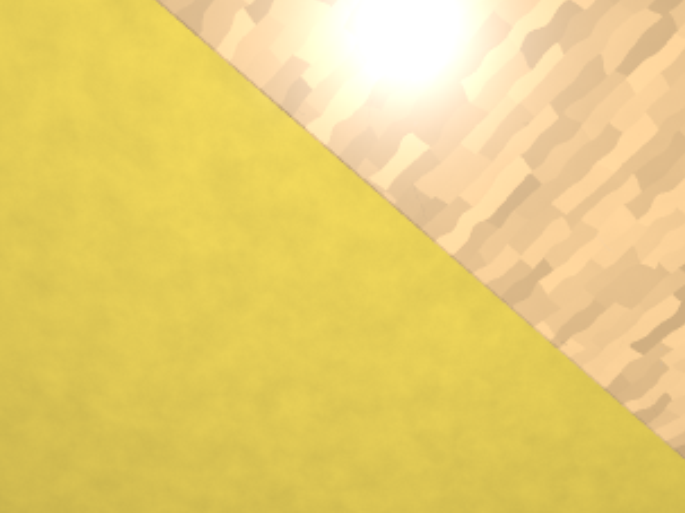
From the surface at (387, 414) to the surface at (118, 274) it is 50.5 cm.
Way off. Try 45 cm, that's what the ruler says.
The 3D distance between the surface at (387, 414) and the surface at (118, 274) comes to 45 cm.
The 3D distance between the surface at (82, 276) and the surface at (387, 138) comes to 85.5 cm.
